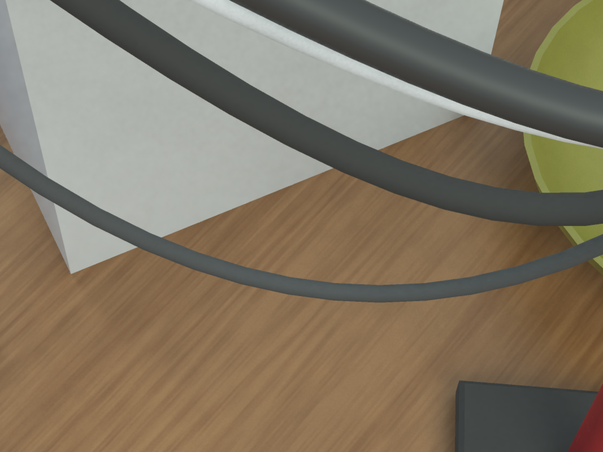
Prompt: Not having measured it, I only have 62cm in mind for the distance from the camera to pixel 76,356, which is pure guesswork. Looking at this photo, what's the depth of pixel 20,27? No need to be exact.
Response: 42cm

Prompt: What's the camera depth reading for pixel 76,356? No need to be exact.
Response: 54cm

